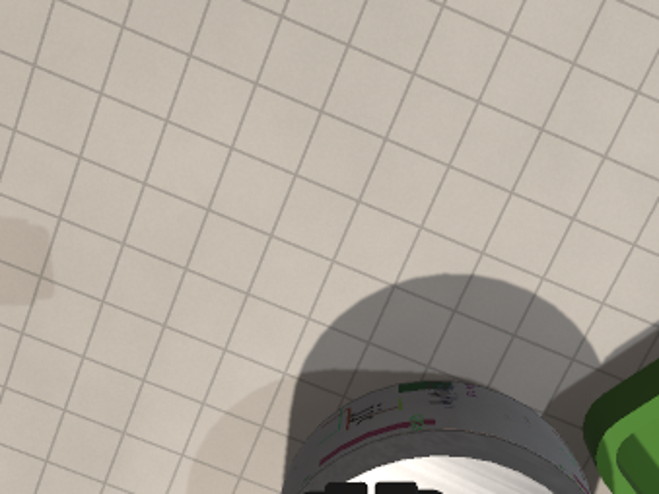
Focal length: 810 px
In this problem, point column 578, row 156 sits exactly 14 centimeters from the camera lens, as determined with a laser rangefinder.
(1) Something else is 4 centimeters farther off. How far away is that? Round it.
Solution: 18 centimeters
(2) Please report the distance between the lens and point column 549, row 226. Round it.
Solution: 14 centimeters
